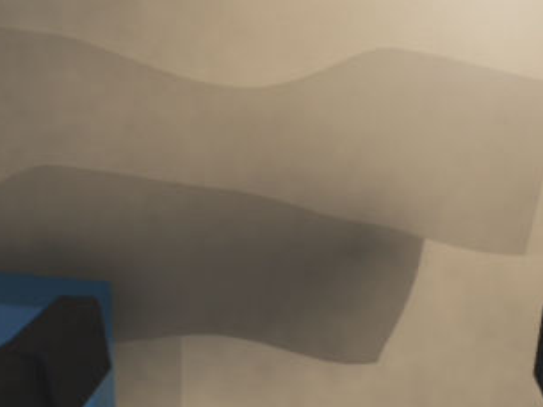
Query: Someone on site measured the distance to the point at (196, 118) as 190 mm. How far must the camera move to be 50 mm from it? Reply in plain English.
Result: That comes to 140 mm.
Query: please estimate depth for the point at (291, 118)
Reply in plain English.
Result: 187 mm.
